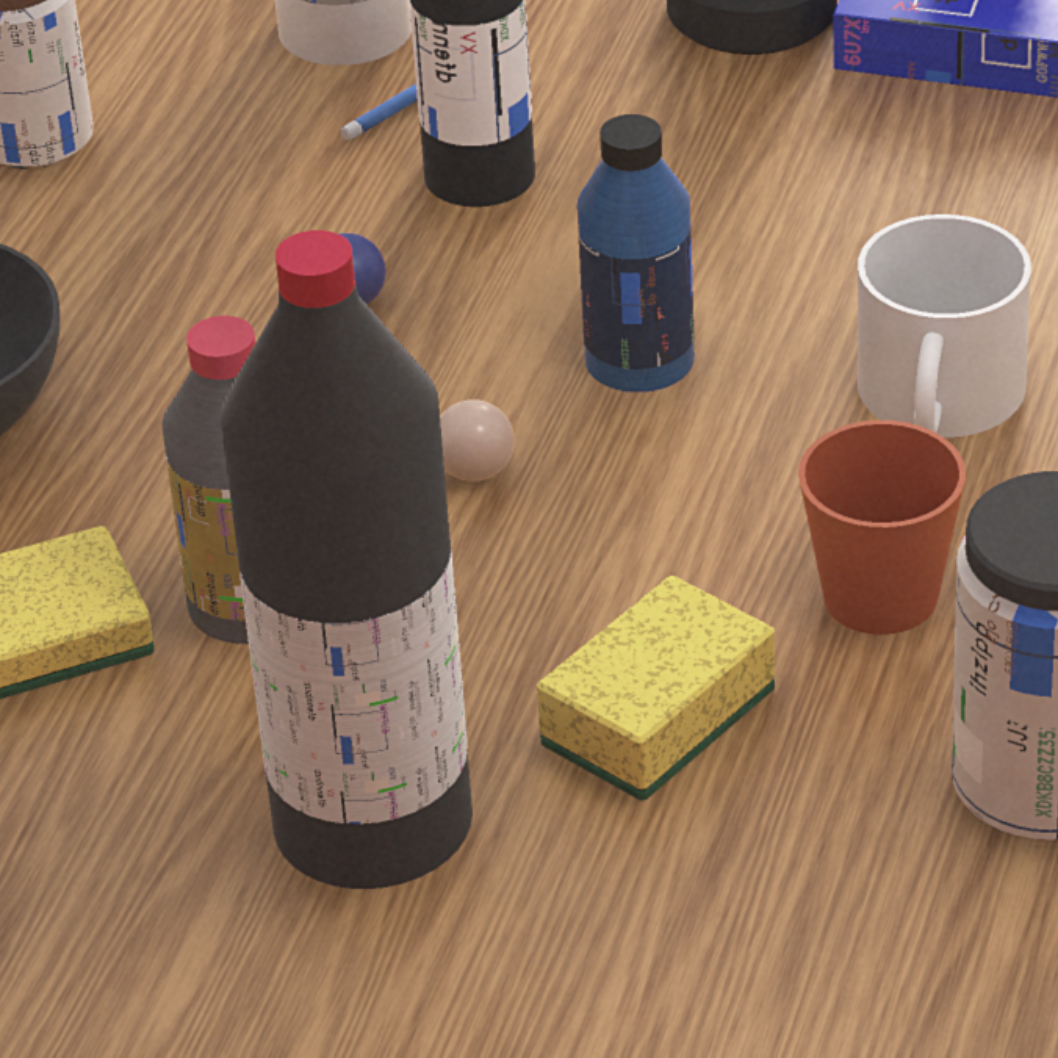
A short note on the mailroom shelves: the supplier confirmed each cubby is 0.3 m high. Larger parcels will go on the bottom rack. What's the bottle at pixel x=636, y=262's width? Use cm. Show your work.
Depth ≈ 192.1 cm
Opposite edges: (580, 255), (691, 251)
Span in the image = √((691 - 580)² + (255 - 251)²) = 111 px
Focal length ≈ 3900 px
Real span = depth · span in the image / focal length = 192.1 · 111 / 3900 = 5.5 cm
